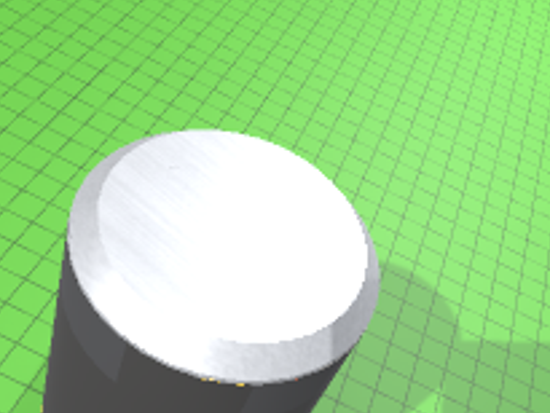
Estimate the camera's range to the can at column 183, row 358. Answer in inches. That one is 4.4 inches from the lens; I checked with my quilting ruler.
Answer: 4.4 inches
